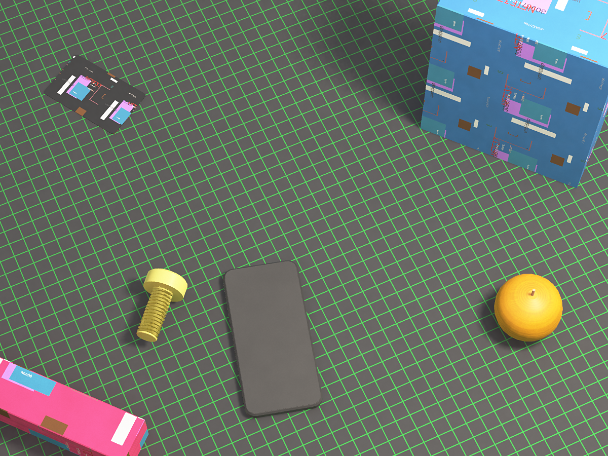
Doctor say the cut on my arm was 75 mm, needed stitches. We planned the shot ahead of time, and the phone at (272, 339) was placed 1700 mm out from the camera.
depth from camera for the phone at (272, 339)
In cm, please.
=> That's given as 170 centimeters.
